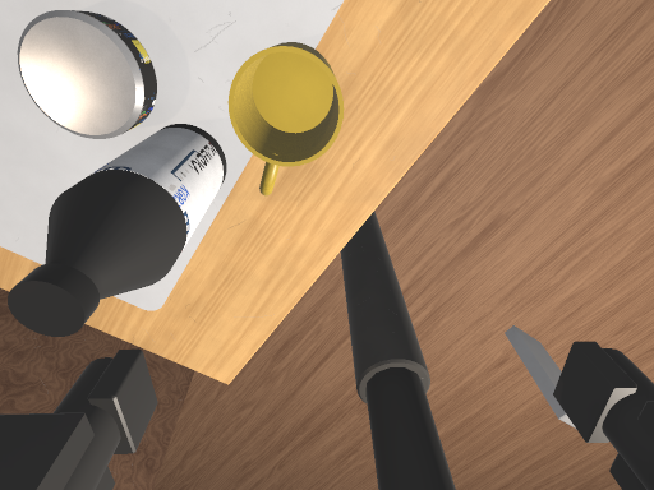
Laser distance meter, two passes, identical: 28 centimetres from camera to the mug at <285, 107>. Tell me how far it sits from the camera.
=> 28 centimetres
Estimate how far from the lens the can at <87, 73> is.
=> about 24 centimetres
